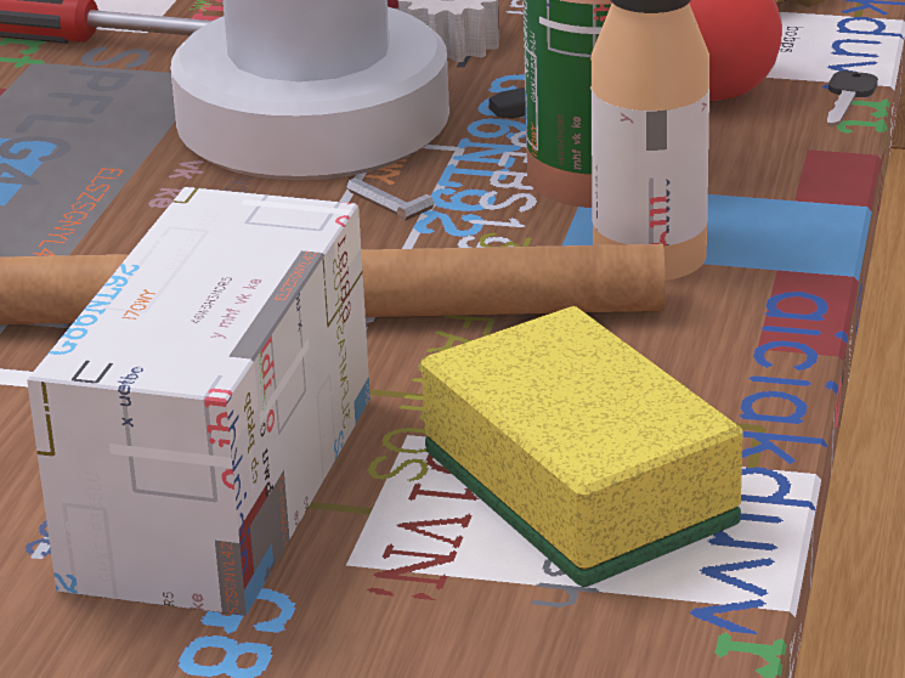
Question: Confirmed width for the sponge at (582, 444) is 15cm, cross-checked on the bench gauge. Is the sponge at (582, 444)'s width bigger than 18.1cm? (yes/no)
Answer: no

